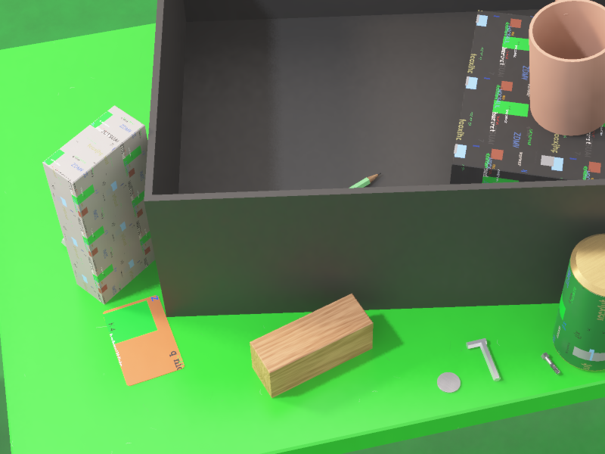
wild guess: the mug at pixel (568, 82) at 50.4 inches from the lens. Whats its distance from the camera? 46 inches.
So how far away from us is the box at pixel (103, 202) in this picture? 43.1 inches.
